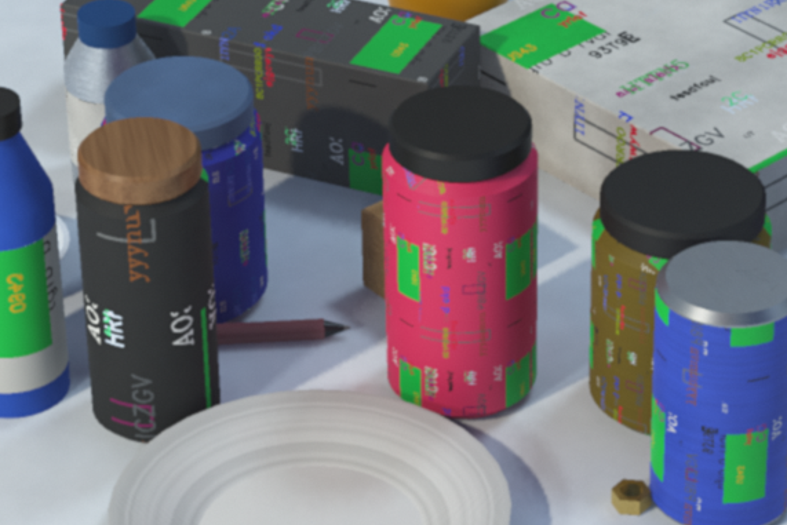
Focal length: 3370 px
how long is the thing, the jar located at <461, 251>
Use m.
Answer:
0.16 m
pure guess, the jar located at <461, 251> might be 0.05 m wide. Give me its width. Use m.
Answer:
0.07 m
